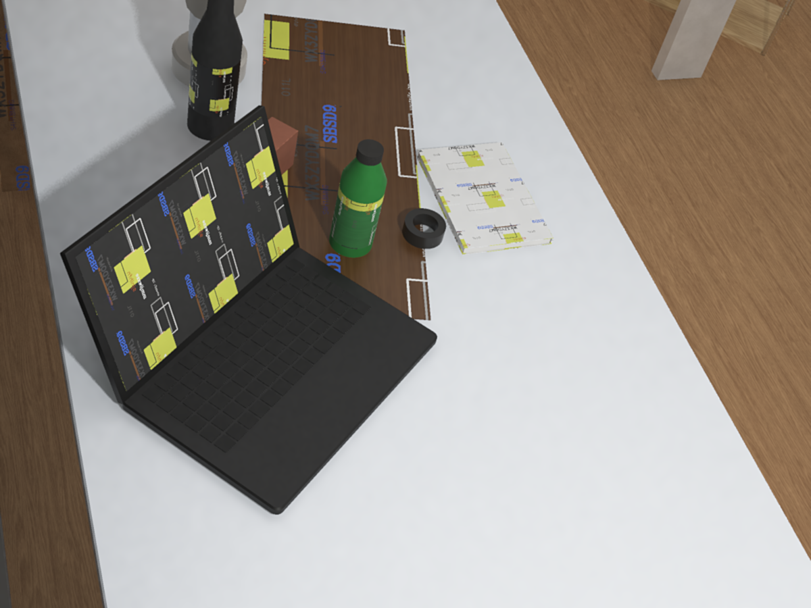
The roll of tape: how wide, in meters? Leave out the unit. 0.05
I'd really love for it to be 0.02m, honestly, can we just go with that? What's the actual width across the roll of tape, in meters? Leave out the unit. 0.05
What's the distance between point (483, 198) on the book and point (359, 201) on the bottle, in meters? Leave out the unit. 0.23
